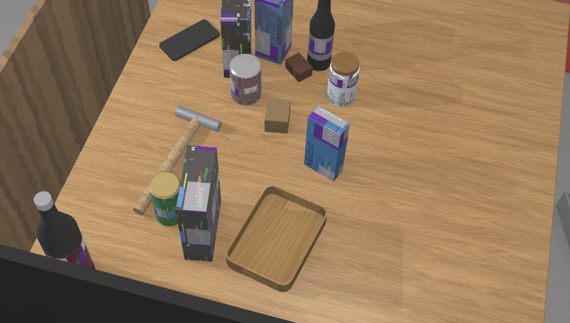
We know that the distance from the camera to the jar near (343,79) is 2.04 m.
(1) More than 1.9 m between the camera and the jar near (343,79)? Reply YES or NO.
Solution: YES
